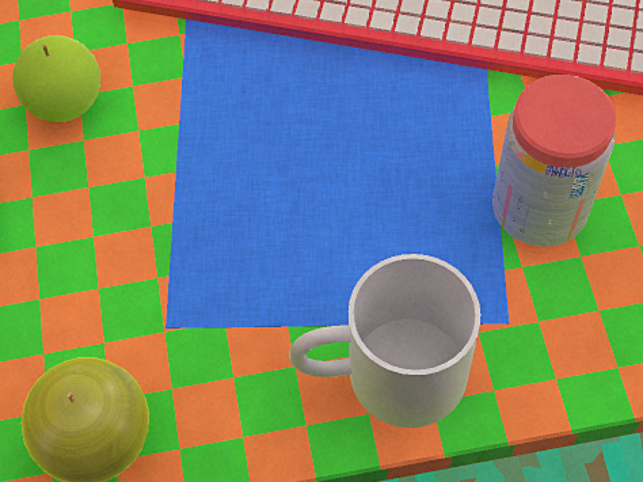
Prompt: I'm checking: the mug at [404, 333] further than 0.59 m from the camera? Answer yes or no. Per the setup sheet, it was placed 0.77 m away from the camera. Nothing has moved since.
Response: Yes.

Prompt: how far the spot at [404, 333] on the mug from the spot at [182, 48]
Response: Straight line: 0.29 m.

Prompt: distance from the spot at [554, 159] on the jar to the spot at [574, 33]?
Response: It comes to 0.2 m.

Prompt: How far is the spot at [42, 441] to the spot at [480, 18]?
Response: Straight line: 0.45 m.

